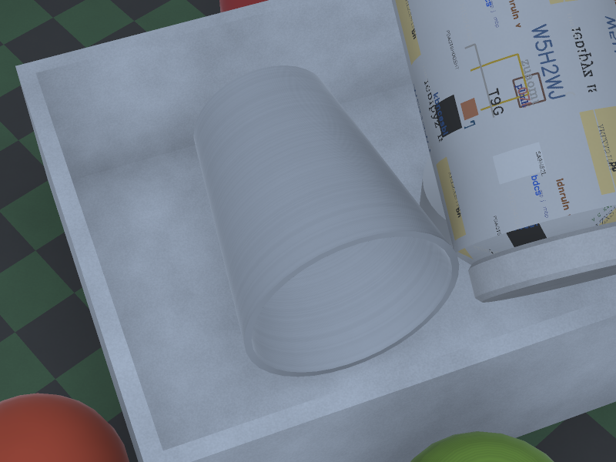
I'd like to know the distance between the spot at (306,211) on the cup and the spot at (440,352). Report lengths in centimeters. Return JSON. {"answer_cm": 10.2}
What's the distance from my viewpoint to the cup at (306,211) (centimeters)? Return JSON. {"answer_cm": 42.5}
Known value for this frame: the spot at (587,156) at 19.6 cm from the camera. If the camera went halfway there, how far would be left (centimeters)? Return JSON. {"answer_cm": 9.8}
